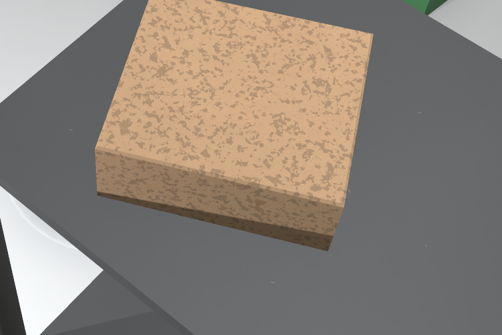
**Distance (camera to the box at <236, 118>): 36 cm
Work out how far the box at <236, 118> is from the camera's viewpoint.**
36 cm.

